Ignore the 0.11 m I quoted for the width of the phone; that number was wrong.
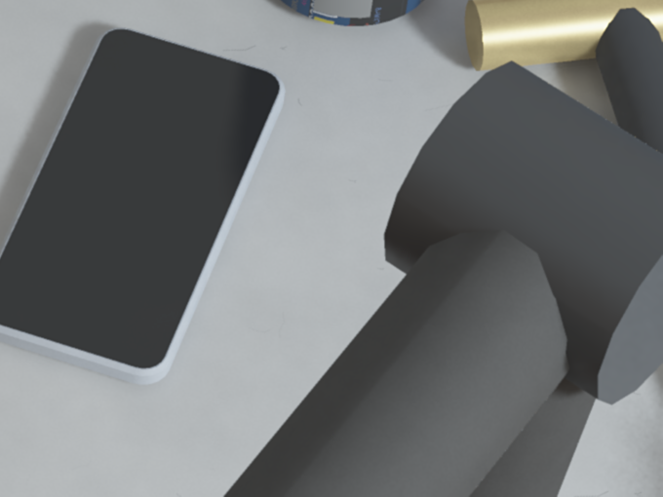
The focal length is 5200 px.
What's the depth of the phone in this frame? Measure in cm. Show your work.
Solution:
Real size ≈ 7.3 cm
Edge pixels: (38, 165), (223, 244)
Apparent size = √((223 - 38)² + (244 - 165)²) = 201 px
Distance = focal length · real size / apparent size = 5200 · 7.3 / 201 = 188.9 cm
